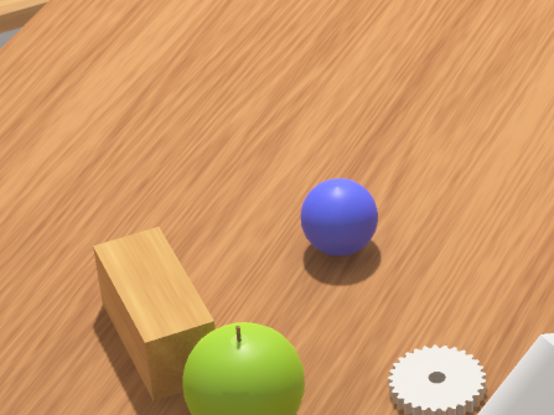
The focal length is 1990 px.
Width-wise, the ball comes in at 1.9 inches.
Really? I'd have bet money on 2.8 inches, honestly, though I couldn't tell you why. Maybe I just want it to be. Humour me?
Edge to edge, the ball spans 1.9 inches.
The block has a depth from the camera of 46.4 inches.
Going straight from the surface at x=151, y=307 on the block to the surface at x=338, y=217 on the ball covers 5.6 inches.
